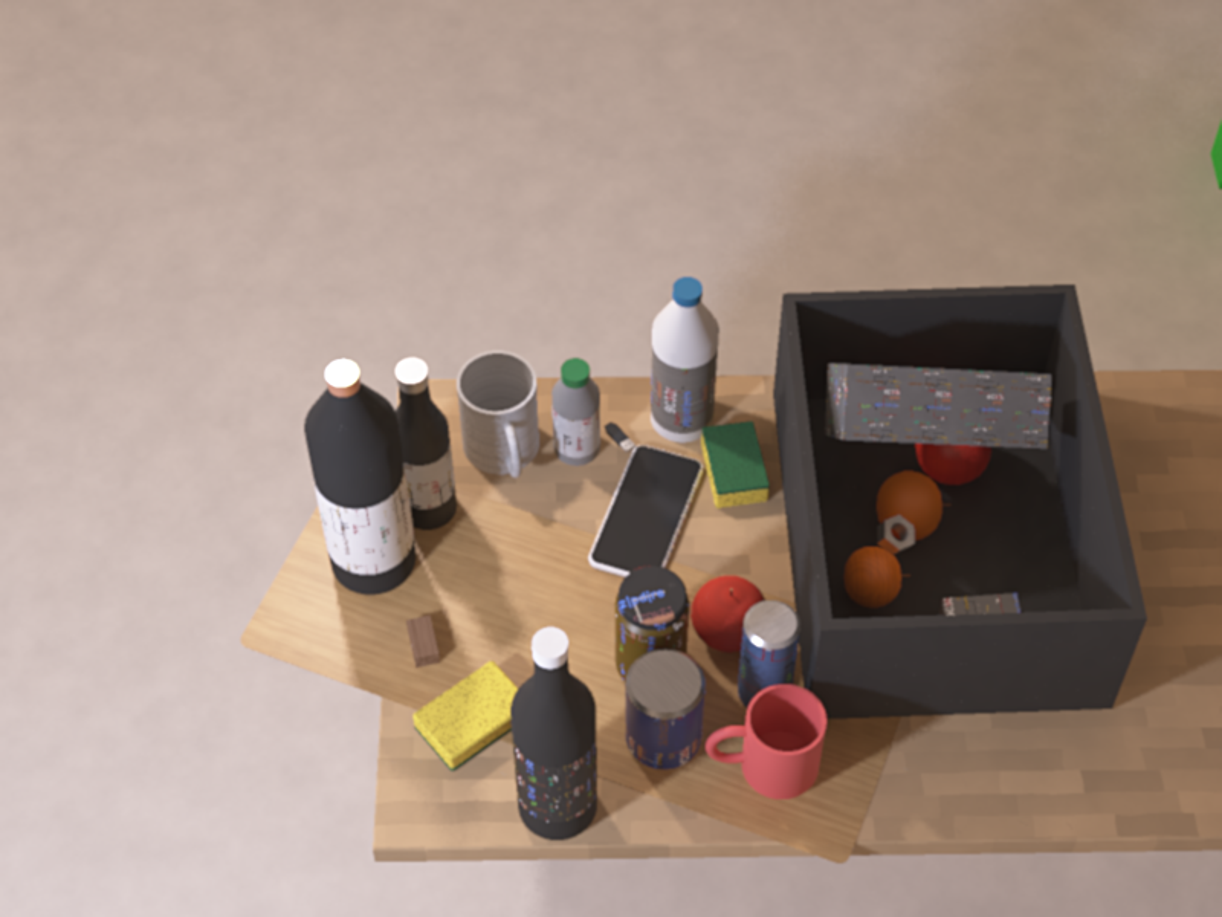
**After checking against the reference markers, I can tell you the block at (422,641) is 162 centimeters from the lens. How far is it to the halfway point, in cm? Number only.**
81

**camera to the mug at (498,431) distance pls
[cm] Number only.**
168

